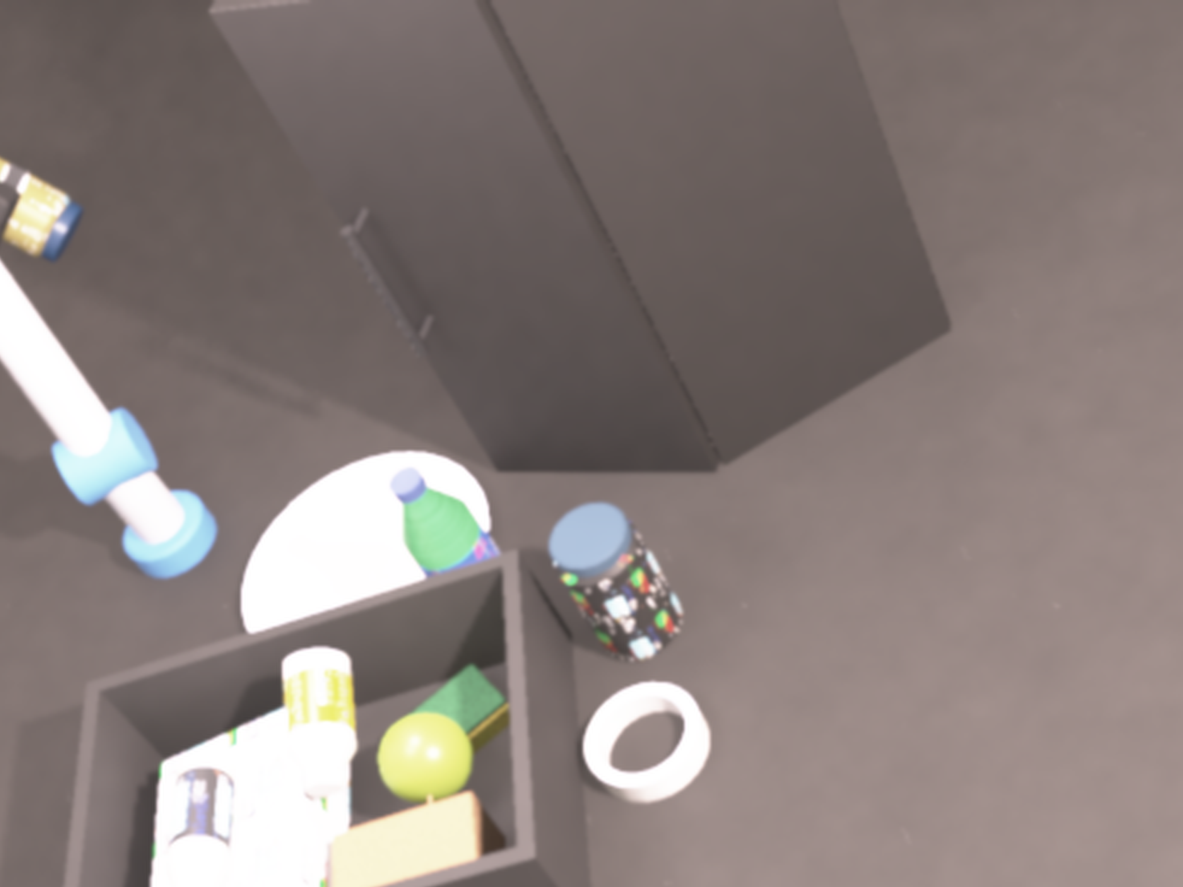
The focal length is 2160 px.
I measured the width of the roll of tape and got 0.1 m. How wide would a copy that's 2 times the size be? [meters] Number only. 0.2
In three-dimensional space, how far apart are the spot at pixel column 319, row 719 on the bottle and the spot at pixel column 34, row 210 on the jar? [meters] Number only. 0.74
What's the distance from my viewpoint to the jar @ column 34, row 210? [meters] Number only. 2.22
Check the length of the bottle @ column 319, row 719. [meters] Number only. 0.12
